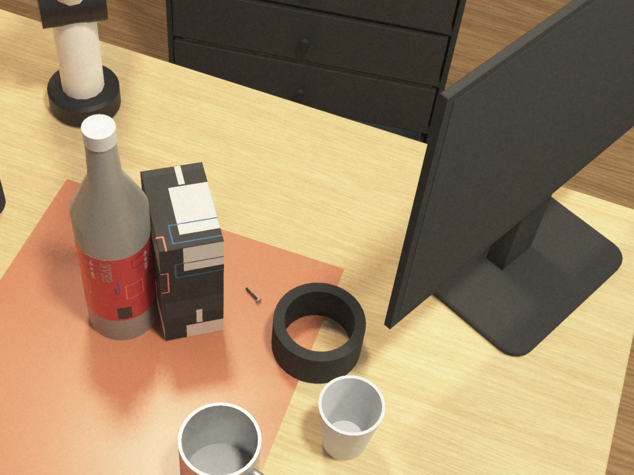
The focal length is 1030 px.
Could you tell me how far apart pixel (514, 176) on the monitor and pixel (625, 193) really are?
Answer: I get 159.7 centimeters.
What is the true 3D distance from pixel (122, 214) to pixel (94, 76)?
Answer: The distance is about 36 centimeters.
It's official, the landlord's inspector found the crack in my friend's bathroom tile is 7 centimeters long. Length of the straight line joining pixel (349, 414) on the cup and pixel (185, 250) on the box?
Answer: Around 24.7 centimeters, point to point.
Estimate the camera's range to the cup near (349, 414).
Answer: 107.6 centimeters or so.
